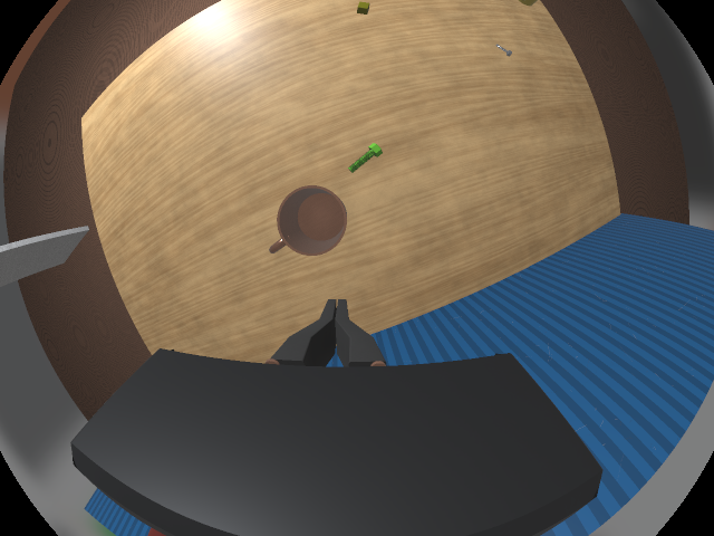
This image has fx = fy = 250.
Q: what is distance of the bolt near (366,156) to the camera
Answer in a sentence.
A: That's 34.8 centimetres.
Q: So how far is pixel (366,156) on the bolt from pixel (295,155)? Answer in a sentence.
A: It's about 11.2 centimetres.
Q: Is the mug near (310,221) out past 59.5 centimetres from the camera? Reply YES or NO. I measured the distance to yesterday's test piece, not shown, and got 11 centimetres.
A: NO
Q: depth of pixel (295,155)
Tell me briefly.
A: About 35.6 centimetres from the camera.
